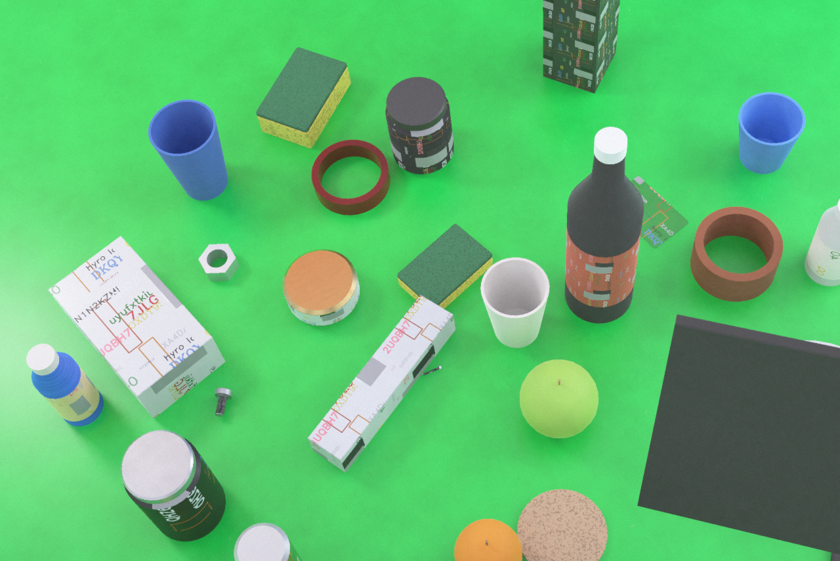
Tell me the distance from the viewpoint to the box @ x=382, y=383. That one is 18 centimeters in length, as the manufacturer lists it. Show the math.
True size: about 18.0 cm (as stated)
Endpoints: (324, 458), (440, 307)
Size in the image = sqrt((440 - 324)^2 + (458 - 307)^2) = 190 px
Focal length: about 1230 px
Distance from the camera = focal length * true size / size in the image = 1230 * 18.0 / 190 = 116.5 cm
